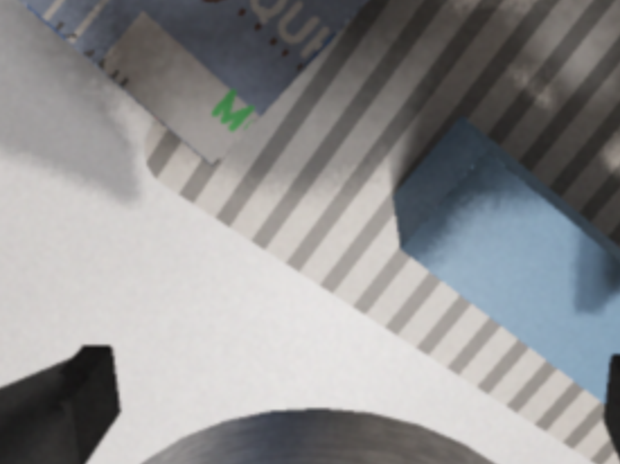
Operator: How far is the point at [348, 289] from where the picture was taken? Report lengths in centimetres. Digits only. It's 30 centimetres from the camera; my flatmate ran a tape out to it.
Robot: 30
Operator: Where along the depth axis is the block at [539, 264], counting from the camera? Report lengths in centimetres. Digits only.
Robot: 23
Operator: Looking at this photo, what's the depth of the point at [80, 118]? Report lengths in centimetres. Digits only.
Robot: 28.6
